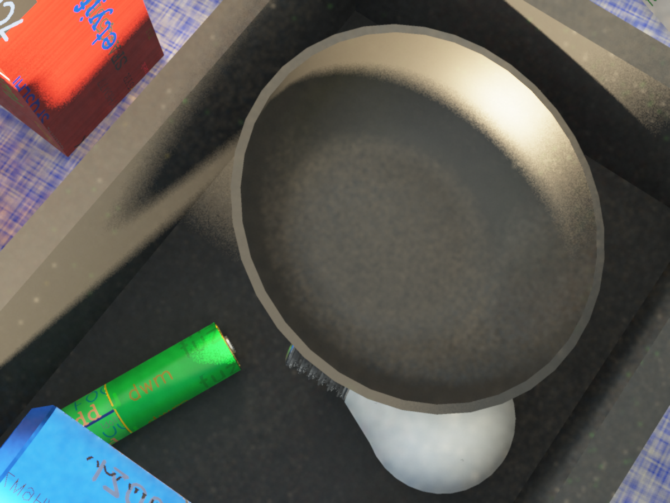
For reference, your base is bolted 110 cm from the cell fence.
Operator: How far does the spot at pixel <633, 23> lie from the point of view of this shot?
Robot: About 39.2 cm
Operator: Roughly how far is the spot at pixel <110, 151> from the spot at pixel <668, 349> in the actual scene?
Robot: About 19.2 cm
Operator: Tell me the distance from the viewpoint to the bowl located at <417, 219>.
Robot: About 31.4 cm
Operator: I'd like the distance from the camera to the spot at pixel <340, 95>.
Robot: About 30.3 cm
